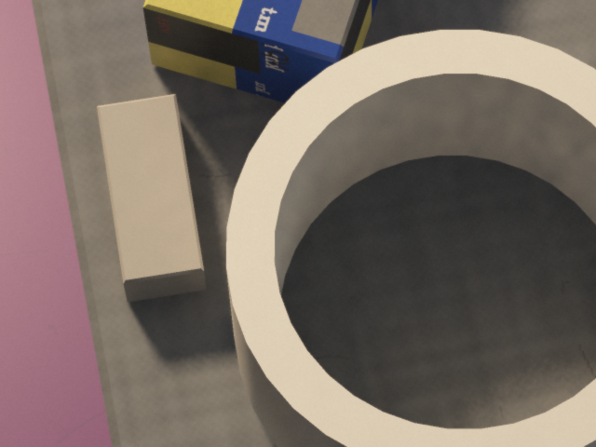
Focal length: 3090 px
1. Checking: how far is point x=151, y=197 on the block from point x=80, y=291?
912 mm
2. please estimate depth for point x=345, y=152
658 mm
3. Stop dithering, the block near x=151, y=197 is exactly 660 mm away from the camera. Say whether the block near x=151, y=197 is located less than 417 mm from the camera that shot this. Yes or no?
no
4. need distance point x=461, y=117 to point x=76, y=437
901 mm
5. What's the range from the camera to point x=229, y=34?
653 mm
